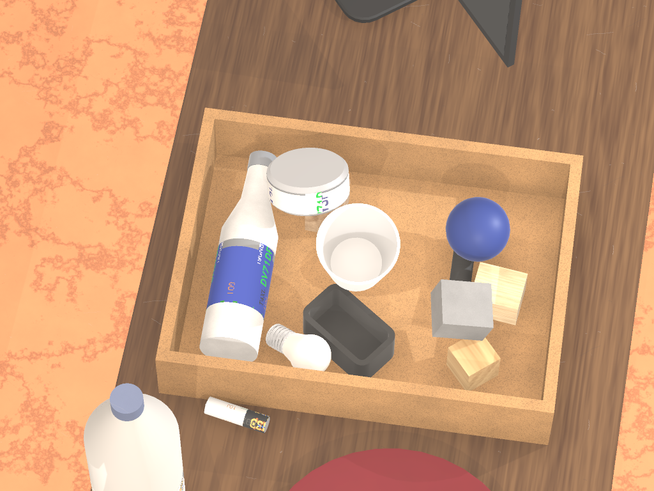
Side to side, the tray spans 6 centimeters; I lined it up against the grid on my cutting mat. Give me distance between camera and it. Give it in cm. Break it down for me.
Actual span: about 6.0 cm (as stated)
Edges: (331, 352), (368, 309)
Span in the image = sqrt((368 - 331)^2 + (352 - 309)^2) = 57 px
Focal length: about 2650 px
Distance = focal length * actual span / span in the image = 2650 * 6.0 / 57 = 278.9 cm
